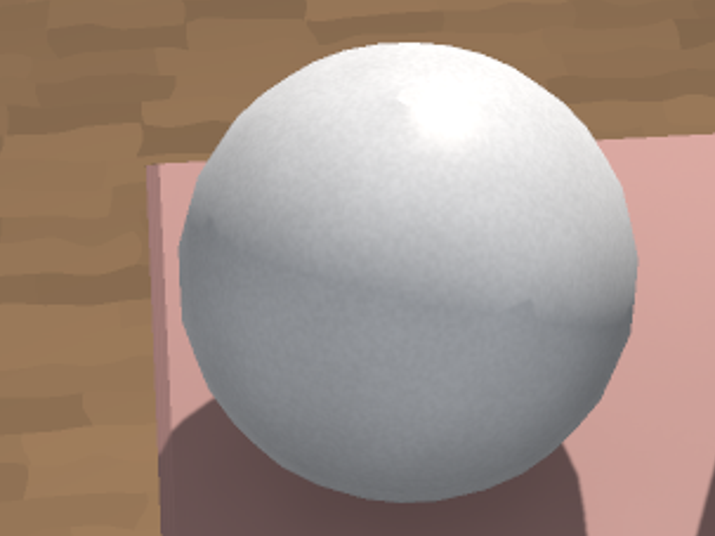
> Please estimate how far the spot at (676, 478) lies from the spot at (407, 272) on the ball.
~61 mm
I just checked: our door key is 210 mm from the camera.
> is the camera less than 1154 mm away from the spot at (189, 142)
nope
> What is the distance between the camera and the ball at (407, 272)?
~335 mm
